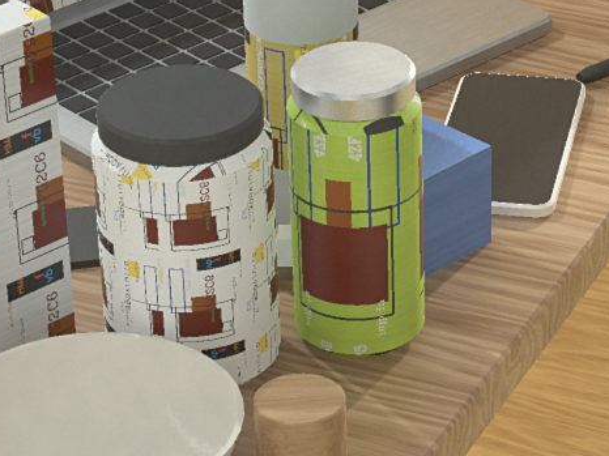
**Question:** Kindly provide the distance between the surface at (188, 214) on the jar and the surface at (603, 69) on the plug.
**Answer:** 41 cm.

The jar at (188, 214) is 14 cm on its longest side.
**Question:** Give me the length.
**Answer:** 14 cm.

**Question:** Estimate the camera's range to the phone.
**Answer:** 167 cm.

